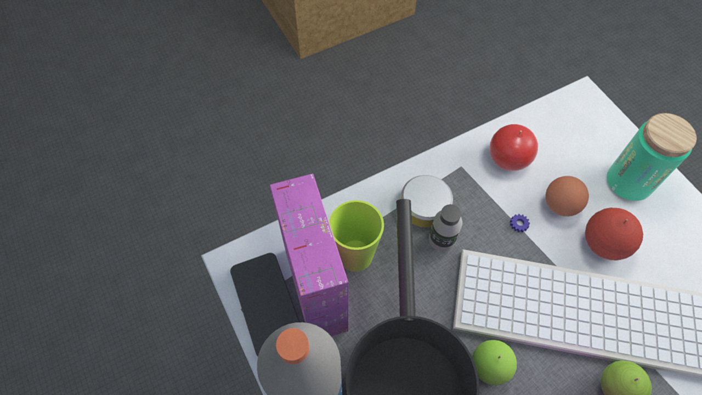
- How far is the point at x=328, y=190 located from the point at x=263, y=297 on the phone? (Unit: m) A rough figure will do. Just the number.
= 1.08
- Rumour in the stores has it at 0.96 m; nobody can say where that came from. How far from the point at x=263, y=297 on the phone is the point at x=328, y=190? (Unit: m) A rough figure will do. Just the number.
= 1.08
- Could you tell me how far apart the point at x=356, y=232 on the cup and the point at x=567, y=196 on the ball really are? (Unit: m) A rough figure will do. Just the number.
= 0.34
